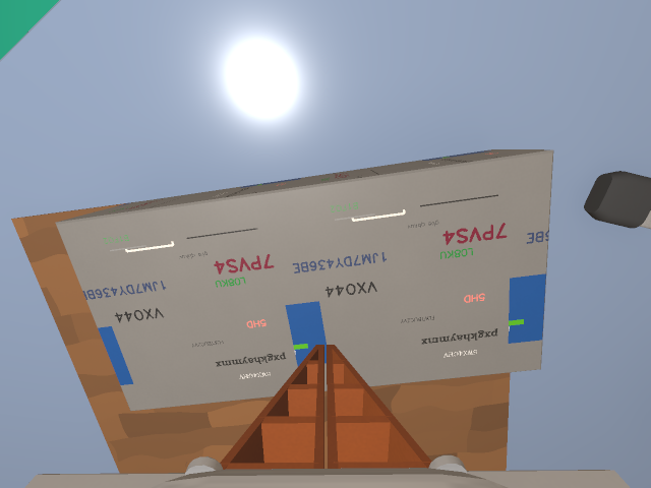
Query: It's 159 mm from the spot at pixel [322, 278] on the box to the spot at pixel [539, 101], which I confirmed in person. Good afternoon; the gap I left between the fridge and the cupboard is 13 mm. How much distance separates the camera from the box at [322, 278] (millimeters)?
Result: Approximately 150 mm
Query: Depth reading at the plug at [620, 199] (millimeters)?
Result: Approximately 179 mm
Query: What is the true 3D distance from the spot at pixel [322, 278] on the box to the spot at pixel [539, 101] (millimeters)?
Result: 159 mm
